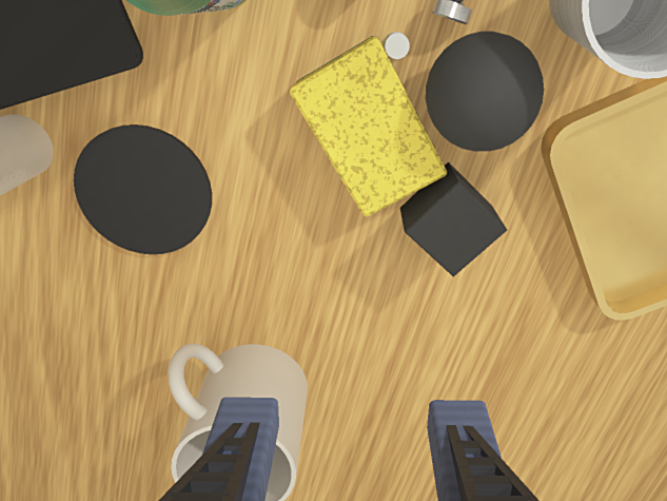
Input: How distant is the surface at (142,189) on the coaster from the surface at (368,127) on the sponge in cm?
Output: 16 centimetres
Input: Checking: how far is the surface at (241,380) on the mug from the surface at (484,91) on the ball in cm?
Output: 24.9 centimetres
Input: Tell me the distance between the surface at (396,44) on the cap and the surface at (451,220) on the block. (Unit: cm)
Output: 10.9 centimetres
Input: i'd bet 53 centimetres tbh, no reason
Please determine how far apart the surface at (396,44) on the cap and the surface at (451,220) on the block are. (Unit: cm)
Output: 10.9 centimetres
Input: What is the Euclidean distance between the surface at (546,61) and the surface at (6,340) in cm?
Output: 43.6 centimetres
